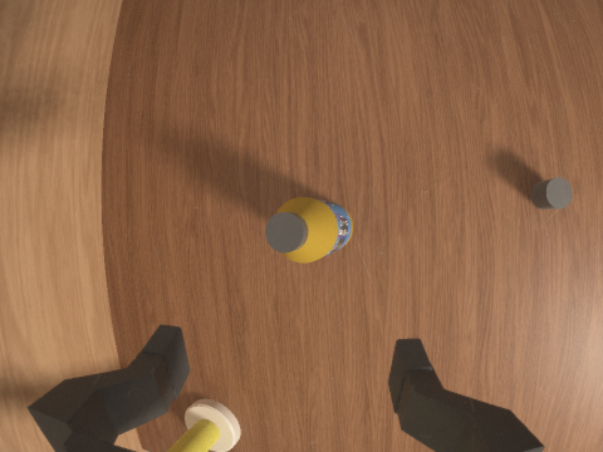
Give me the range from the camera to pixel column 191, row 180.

452 mm or so.

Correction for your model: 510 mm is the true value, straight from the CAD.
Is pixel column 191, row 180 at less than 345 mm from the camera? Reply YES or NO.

NO

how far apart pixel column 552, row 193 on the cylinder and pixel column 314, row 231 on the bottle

I get 278 mm.

